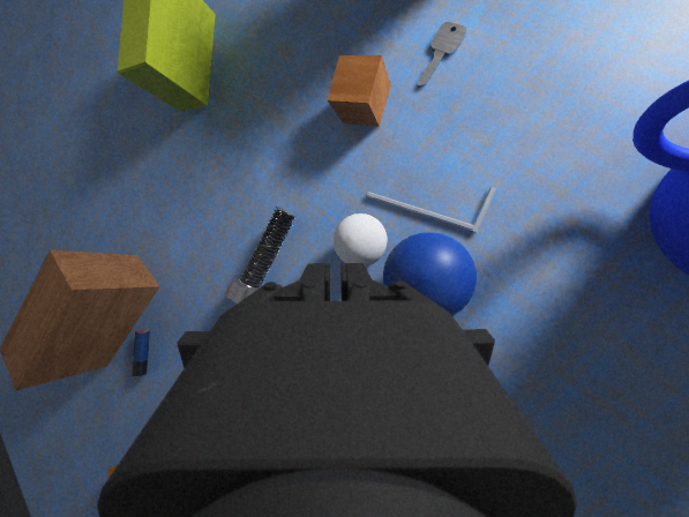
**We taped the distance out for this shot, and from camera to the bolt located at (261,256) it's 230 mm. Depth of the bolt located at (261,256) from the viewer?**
230 mm

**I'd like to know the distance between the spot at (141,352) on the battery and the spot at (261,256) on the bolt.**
198 mm

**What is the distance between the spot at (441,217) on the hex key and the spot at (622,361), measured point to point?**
133 mm

